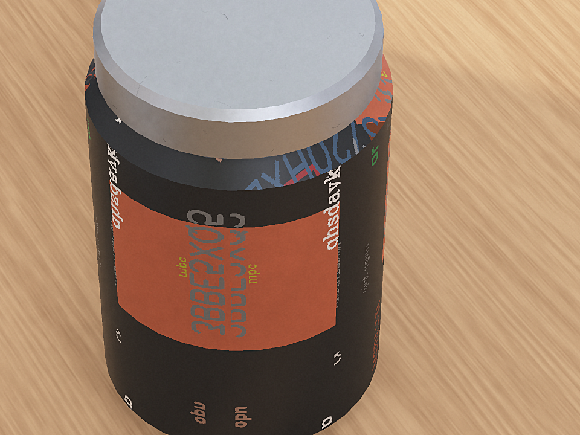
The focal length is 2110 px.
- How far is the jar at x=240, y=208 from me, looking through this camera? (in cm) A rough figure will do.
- The depth is 48 cm.
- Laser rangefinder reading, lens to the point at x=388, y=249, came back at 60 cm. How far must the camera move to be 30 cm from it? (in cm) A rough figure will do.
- It works out to 30 cm.
